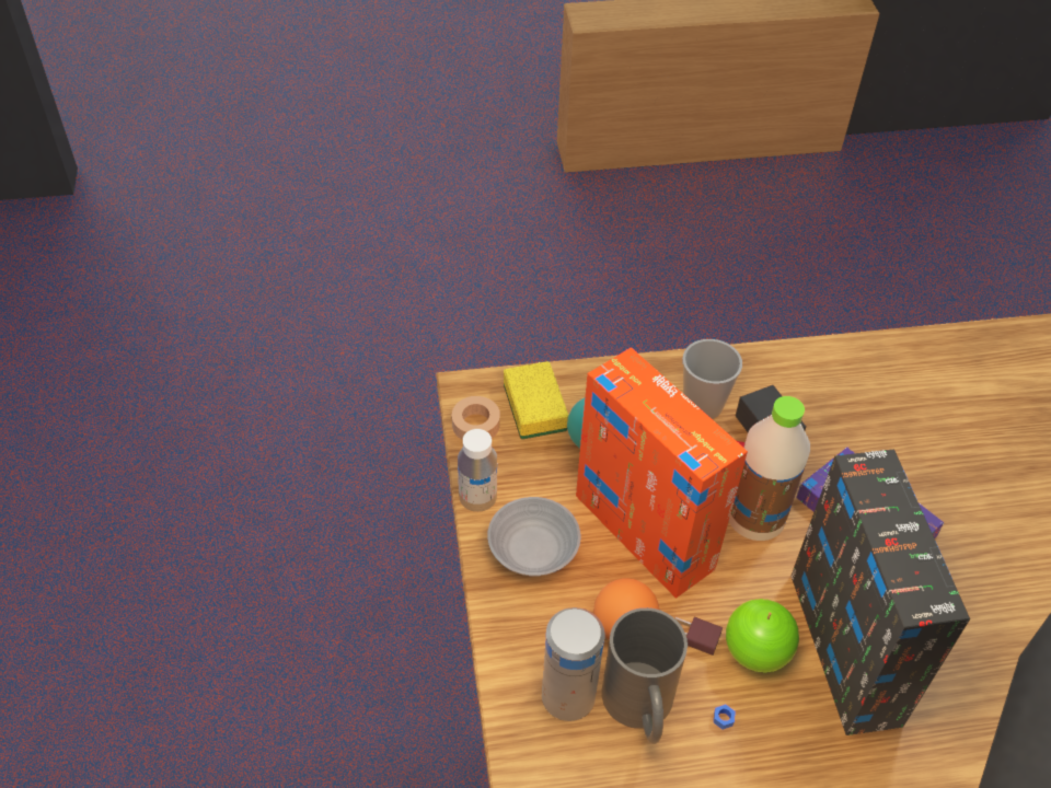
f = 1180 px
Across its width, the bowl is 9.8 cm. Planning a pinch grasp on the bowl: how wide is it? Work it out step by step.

True span ≈ 9.8 cm (as stated)
So the width is 9.8 cm.
